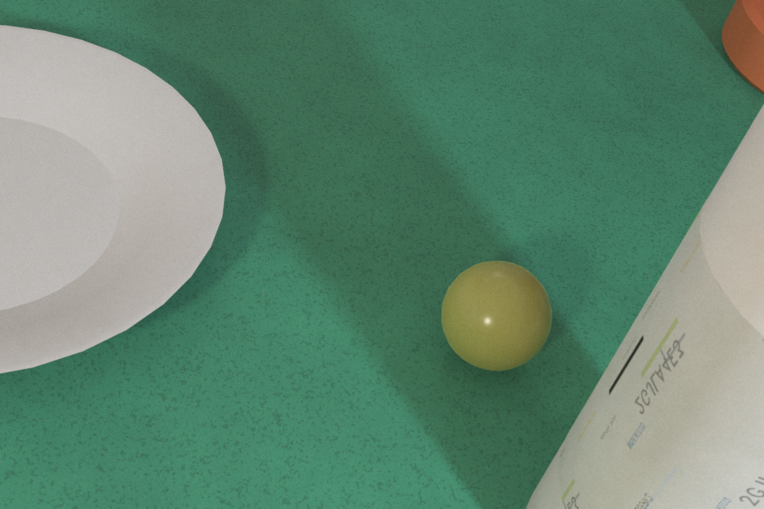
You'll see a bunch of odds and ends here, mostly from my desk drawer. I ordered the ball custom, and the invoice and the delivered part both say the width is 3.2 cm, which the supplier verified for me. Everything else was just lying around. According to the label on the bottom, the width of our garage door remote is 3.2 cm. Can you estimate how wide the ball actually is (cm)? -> 3.2 cm
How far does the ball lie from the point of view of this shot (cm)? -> 28.1 cm
